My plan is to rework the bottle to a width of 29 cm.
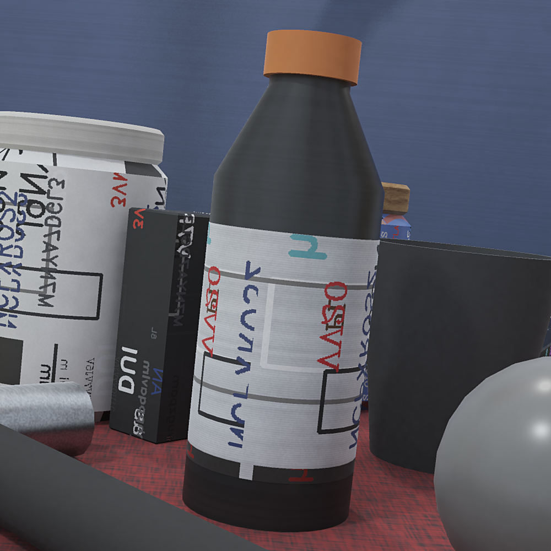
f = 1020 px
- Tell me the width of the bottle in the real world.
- Roughly 5.3 cm
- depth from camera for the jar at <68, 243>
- Roughly 40.1 cm
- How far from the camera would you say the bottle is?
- Roughly 30.2 cm
